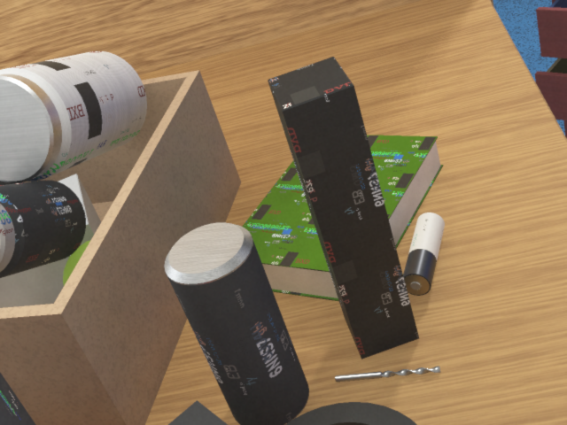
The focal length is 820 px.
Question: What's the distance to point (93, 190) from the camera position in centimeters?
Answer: I'd estimate 80.7cm.

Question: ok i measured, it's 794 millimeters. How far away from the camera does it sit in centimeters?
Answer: The camera is 79.4cm from point (93, 190).

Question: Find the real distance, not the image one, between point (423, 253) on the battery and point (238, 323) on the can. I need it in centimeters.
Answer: Straight line: 17.5cm.

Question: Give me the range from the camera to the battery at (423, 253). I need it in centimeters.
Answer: The camera is 57.9cm from the battery at (423, 253).

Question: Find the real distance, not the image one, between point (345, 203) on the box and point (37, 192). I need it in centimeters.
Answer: Straight line: 23.4cm.

